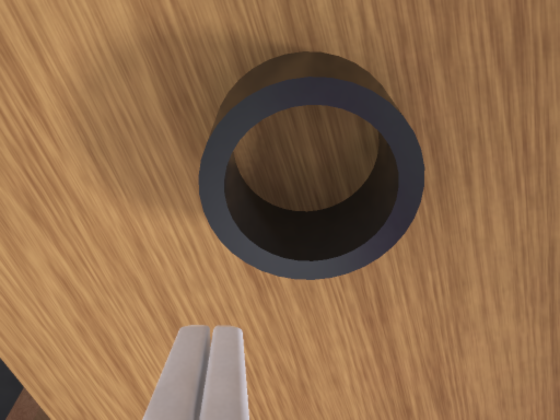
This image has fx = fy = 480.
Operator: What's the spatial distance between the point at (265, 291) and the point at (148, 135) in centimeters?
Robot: 11.8
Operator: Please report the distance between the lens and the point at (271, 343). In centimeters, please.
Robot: 32
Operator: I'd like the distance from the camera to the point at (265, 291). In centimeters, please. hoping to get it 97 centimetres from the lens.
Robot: 29.8
